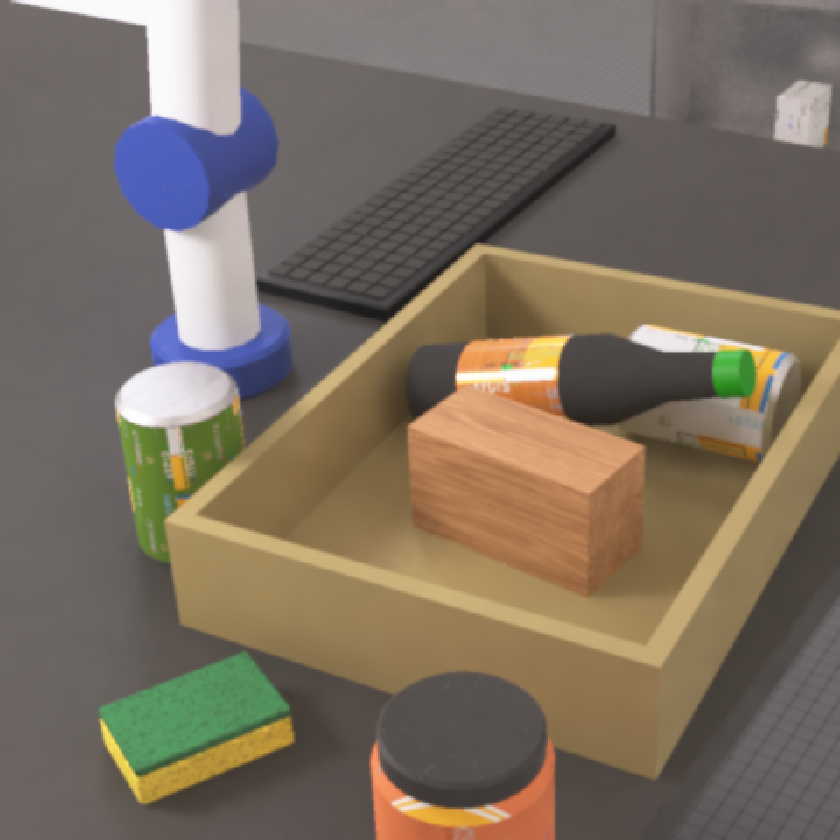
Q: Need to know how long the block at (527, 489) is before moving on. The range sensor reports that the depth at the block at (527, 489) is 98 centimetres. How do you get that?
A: Distance from the camera = 98.0 cm (given)
Edges: (409, 450), (640, 530)
Size in pixels = √((640 - 409)² + (530 - 450)²) = 244 px
Focal length ≈ 1590 px
True size = distance from the camera · size in pixels / focal length = 98.0 · 244 / 1590 = 15.0 cm
